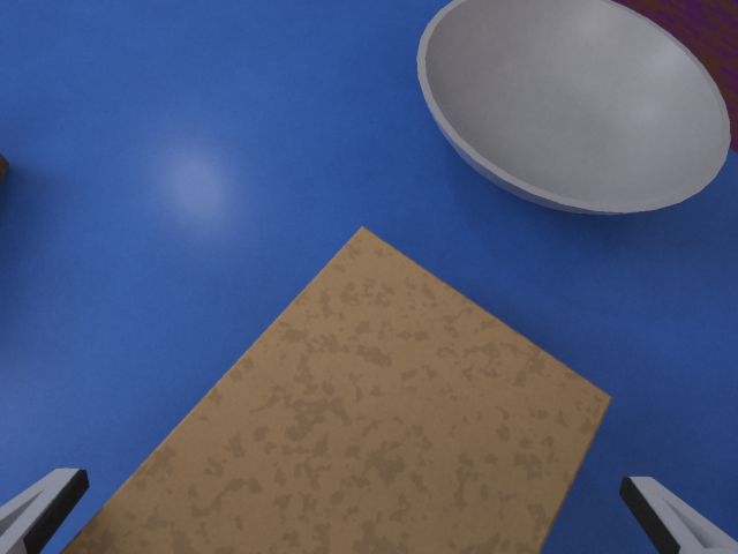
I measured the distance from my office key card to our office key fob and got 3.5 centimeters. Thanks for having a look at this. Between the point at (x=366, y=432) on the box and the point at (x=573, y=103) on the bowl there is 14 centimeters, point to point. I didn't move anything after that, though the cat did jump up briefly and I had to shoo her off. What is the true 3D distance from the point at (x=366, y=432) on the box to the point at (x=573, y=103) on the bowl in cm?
14 centimeters
